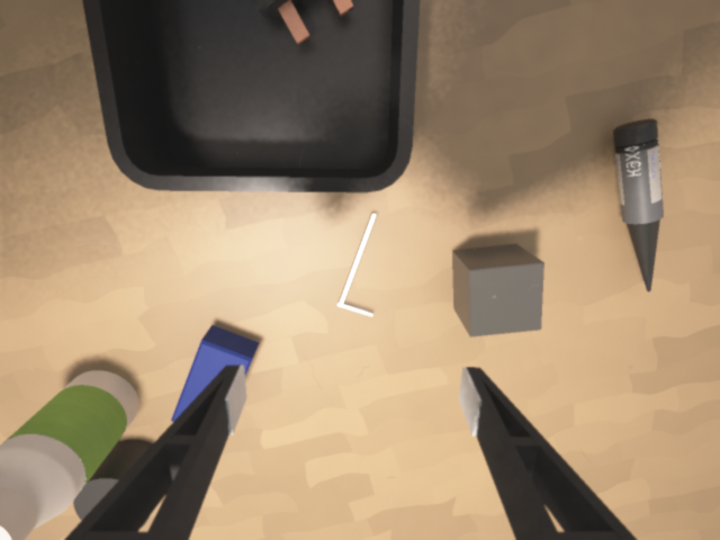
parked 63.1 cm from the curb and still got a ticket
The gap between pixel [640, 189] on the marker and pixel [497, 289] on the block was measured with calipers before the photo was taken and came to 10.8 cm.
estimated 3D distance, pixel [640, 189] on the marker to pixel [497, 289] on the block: 10.8 cm
